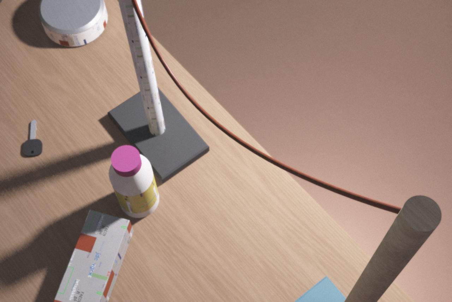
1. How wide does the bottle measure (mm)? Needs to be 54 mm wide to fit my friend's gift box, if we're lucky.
Maybe 44 mm.
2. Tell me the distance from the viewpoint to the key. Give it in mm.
It's 810 mm away.
